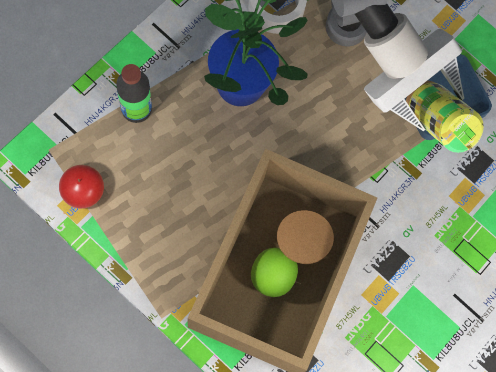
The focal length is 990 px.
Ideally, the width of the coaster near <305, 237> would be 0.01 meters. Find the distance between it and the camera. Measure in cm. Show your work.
True span ≈ 9.3 cm
Edges: (277, 237), (333, 237)
Apparent span = 333 - 277 = 56 px
Depth = focal length × true span / apparent span = 990 × 9.3 / 56 = 164.4 cm
